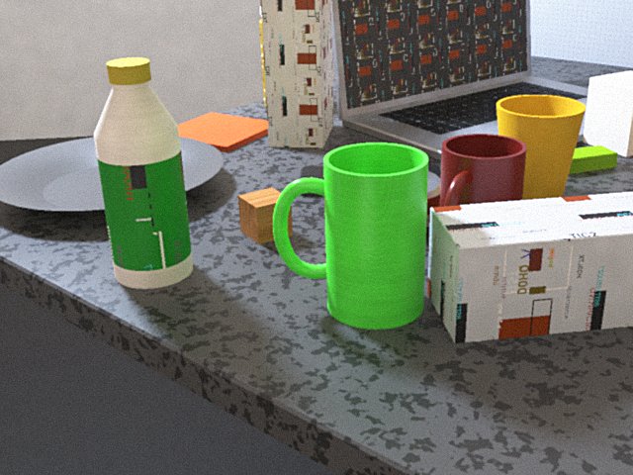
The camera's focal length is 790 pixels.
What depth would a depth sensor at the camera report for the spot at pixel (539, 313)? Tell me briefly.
Looks like 51.3 cm.
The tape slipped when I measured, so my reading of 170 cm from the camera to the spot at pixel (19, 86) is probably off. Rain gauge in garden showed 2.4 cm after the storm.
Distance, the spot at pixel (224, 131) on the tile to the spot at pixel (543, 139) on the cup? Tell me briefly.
Around 40.7 cm.
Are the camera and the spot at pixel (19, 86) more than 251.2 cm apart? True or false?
true
